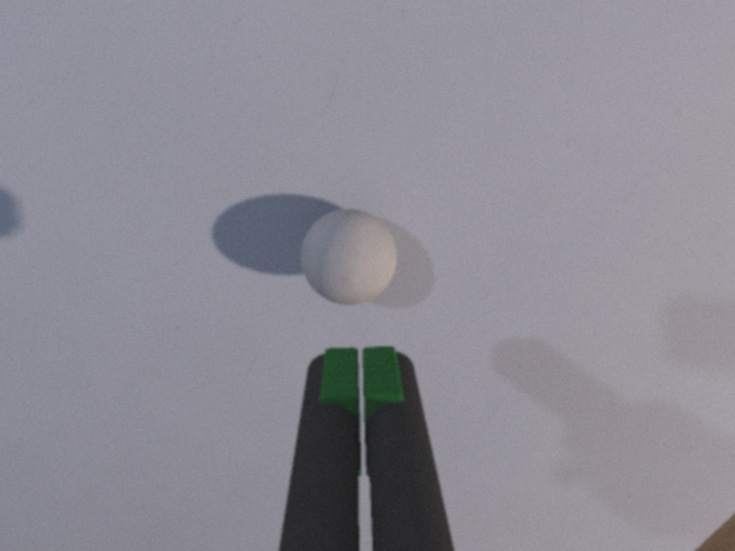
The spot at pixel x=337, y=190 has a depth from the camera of 21 cm.
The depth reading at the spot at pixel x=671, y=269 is 25 cm.
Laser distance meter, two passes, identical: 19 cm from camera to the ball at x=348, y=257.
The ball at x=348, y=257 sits 19 cm from the camera.
